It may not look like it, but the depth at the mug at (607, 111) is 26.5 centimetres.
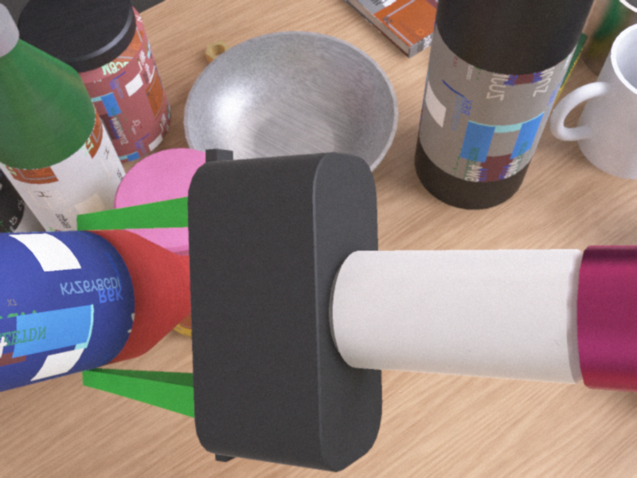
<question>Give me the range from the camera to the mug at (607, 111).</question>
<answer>26.5 centimetres</answer>
